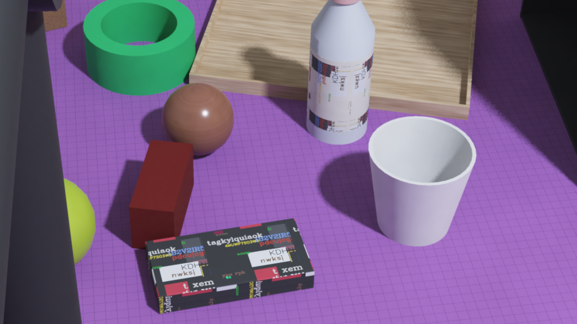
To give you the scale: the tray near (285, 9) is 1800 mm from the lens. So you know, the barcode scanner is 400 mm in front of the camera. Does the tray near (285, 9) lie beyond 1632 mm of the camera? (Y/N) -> Y
